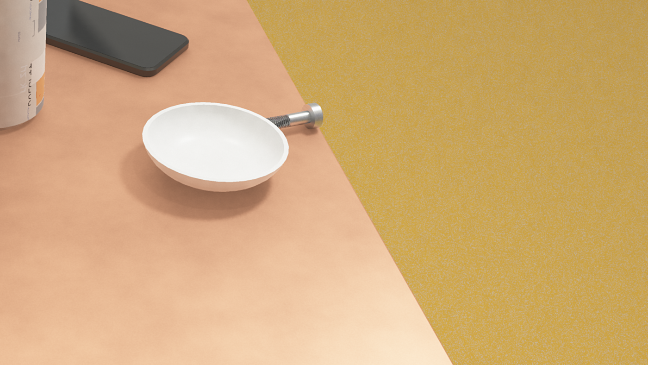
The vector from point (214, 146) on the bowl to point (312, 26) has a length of 204.4 centimeters.
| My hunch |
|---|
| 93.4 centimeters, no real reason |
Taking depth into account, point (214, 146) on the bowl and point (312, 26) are 204.4 centimeters apart.
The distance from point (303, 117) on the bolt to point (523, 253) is 138.3 centimeters.
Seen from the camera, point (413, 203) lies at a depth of 224.3 centimeters.
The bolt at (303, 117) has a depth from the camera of 85 centimeters.
